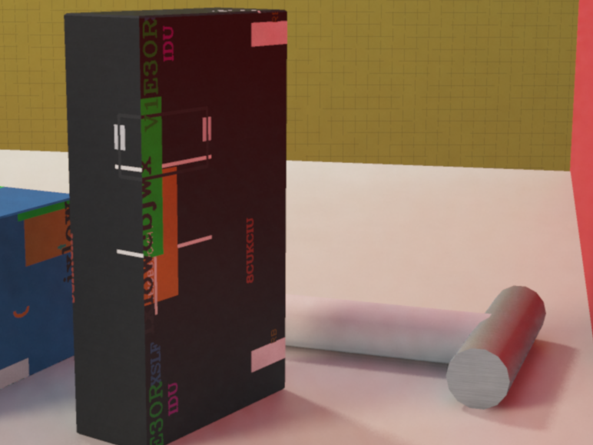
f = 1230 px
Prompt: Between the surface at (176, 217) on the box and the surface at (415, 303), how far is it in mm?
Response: A string stretched from the surface at (176, 217) on the box to the surface at (415, 303) would measure 247 mm.

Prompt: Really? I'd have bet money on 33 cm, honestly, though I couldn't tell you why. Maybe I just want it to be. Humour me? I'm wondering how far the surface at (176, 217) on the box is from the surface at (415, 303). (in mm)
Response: The 3D distance between the surface at (176, 217) on the box and the surface at (415, 303) comes to 247 mm.

